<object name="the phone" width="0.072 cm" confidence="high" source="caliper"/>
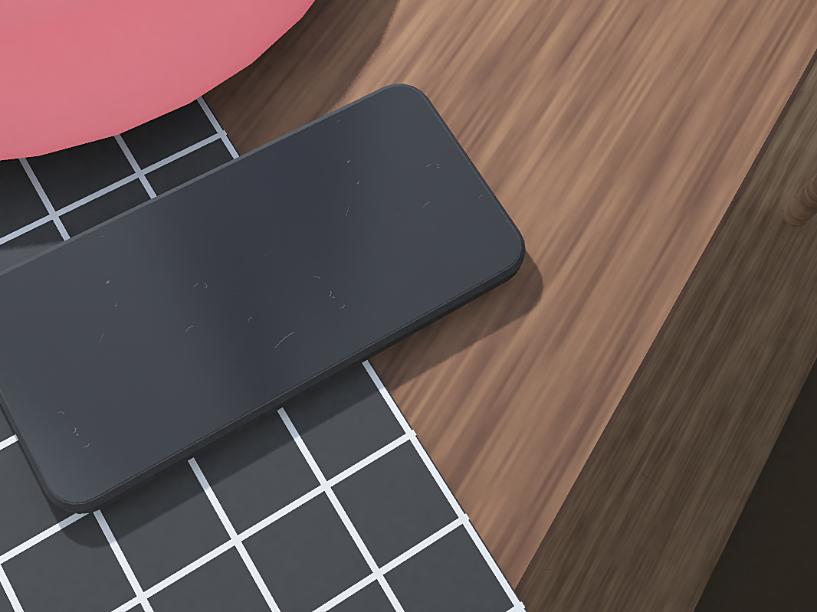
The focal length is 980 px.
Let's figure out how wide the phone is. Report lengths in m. That 0.072 cm doesn't fit this picture. I'd estimate 0.072 metres.
